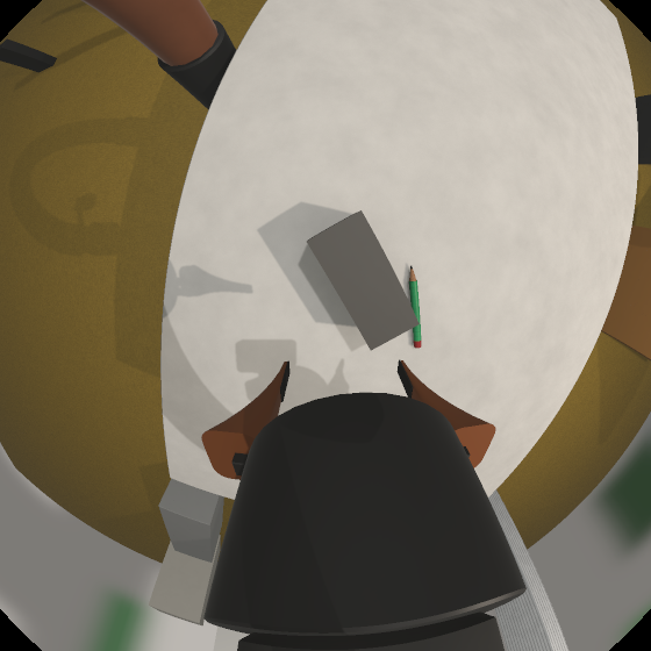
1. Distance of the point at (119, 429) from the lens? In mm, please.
1218
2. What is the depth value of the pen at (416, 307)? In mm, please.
288
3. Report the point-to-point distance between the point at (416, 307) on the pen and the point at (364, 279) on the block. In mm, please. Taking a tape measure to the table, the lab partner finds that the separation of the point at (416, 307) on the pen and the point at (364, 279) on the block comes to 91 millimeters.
91
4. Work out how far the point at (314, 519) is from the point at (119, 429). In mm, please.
1757
